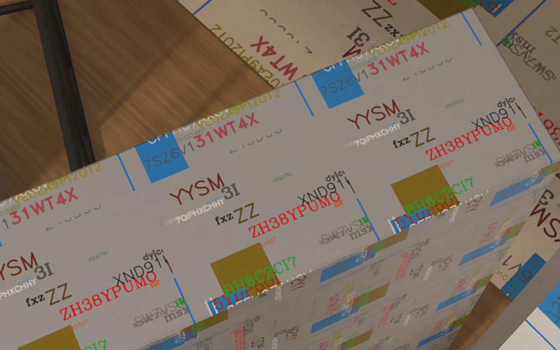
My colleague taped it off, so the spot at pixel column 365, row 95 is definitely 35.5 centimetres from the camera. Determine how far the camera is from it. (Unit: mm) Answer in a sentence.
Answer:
The spot at pixel column 365, row 95 is at a depth of 355 millimeters.
